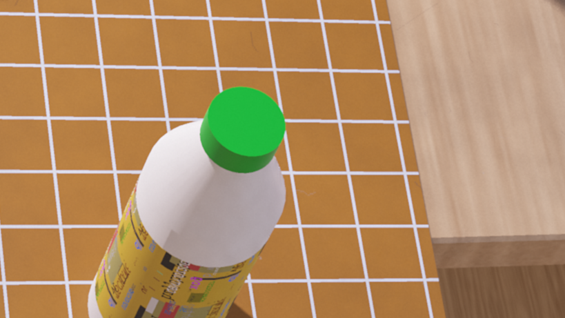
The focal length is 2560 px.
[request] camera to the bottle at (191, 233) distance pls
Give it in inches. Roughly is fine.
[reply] 38 in.
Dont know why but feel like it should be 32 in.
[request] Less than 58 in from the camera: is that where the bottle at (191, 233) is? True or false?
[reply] true
